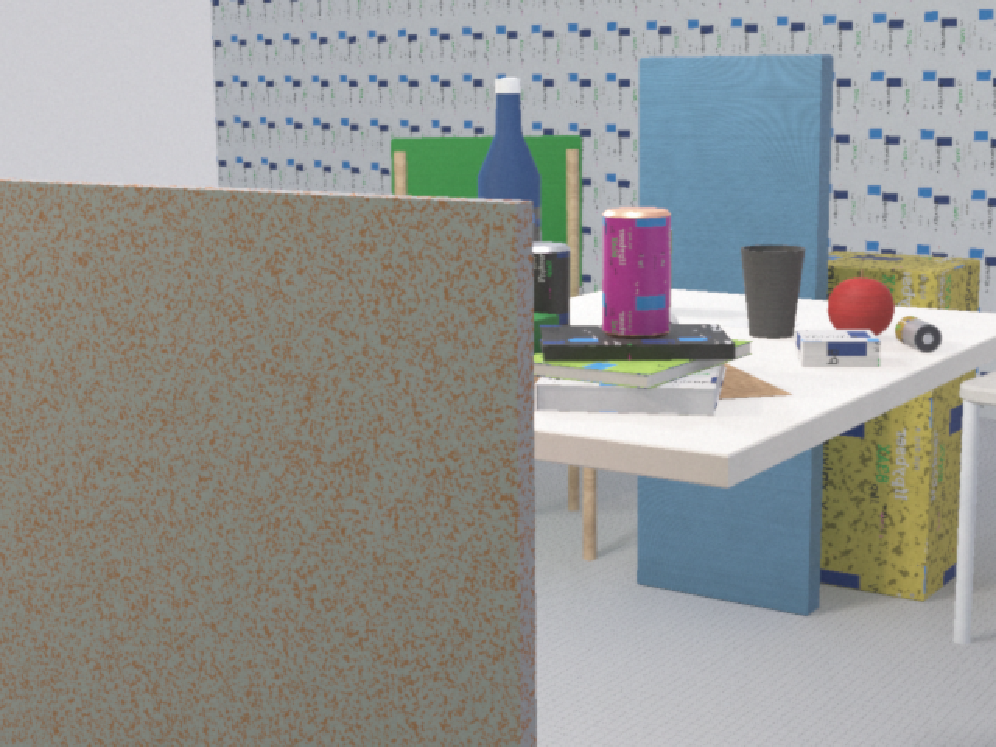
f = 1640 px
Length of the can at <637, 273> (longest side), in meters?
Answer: Roughly 0.13 metres.
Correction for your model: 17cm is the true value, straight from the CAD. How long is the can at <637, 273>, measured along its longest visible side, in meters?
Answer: 0.17 metres.
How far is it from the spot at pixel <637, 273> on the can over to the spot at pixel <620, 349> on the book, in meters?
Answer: Roughly 0.1 metres.
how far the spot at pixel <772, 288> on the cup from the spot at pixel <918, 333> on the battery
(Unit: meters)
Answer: Roughly 0.25 metres.
